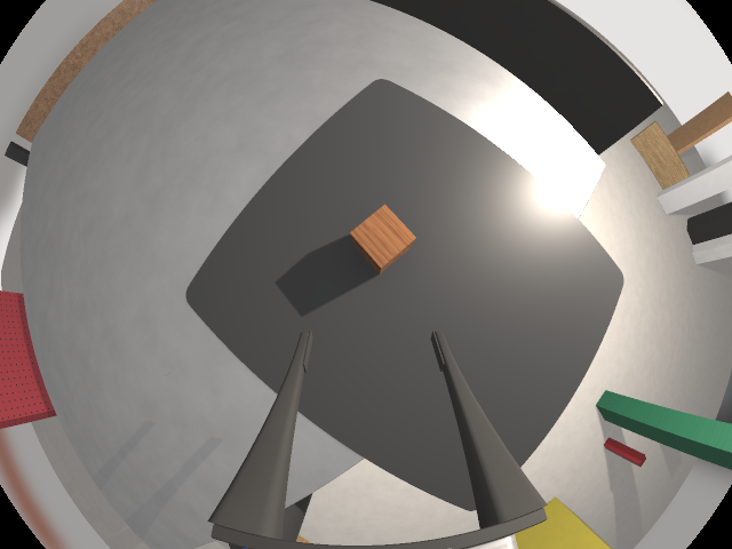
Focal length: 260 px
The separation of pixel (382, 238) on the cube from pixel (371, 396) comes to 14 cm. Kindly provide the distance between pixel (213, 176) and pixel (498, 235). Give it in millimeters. 318mm
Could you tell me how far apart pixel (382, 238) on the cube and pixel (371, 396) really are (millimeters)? 140mm
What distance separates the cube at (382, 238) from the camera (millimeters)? 201mm
